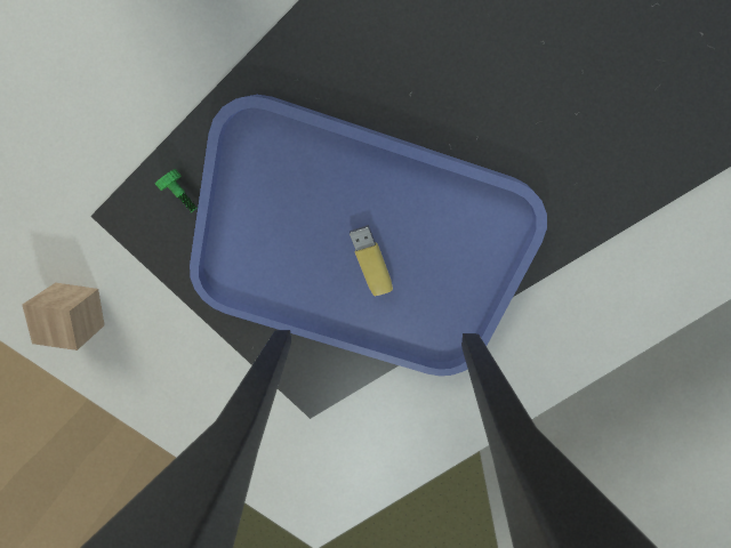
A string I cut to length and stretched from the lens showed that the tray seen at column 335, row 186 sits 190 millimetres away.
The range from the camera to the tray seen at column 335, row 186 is 190 millimetres.
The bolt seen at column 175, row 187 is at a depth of 190 millimetres.
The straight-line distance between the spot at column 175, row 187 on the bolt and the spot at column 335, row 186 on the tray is 68 millimetres.
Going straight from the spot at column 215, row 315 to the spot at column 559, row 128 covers 178 millimetres.
